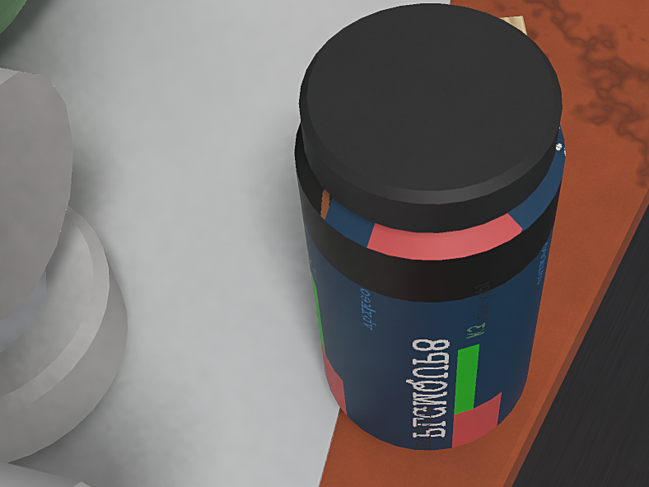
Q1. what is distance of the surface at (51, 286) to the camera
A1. approx. 34.7 cm

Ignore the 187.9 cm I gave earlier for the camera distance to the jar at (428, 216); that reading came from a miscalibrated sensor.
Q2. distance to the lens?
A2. approx. 24.2 cm

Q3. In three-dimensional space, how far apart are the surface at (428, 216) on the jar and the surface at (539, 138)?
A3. approx. 3 cm

